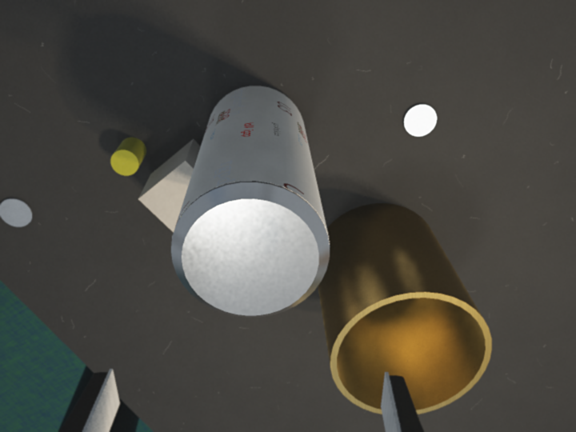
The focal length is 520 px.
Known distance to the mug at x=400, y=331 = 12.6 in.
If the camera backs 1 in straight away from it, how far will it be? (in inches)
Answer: 13.6 in.
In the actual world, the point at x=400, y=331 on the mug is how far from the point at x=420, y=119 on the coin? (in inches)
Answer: 5.1 in.
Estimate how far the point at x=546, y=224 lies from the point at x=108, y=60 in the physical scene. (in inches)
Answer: 10.8 in.
